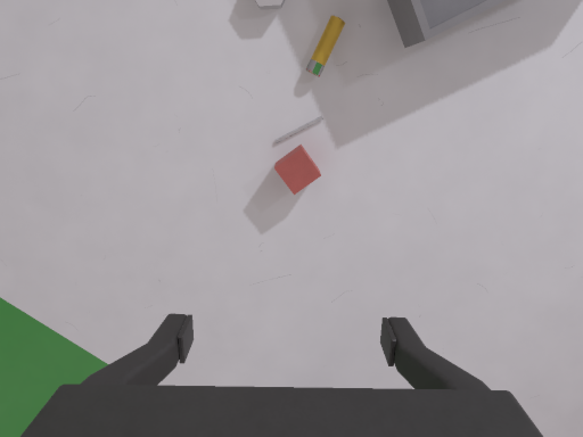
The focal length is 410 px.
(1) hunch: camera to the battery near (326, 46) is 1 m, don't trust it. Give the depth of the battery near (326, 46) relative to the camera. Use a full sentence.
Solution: Relative to the camera, the battery near (326, 46) sits at a depth of 0.357 m.
